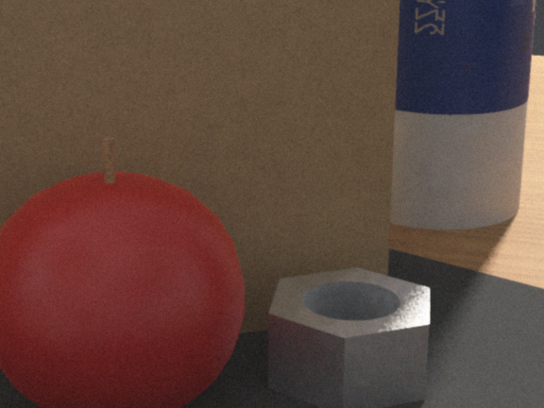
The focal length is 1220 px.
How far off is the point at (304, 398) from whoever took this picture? 29.6 cm
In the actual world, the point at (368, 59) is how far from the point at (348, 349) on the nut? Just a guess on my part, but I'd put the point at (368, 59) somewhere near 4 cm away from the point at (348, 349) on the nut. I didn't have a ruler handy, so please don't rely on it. 8 cm
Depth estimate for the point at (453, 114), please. 40.2 cm
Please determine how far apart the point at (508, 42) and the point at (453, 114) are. 2.9 cm
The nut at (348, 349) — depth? 28.5 cm
